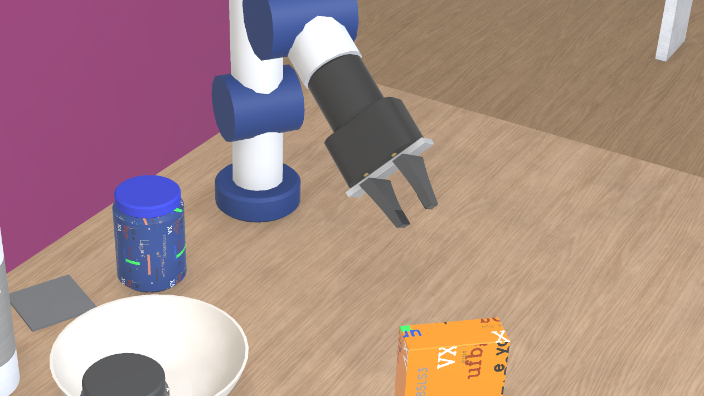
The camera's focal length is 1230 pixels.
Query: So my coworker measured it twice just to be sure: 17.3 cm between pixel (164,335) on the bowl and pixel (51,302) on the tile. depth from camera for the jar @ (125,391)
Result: 114.9 cm
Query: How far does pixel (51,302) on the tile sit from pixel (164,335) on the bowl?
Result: 17.3 cm
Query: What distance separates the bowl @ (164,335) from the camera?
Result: 143 cm
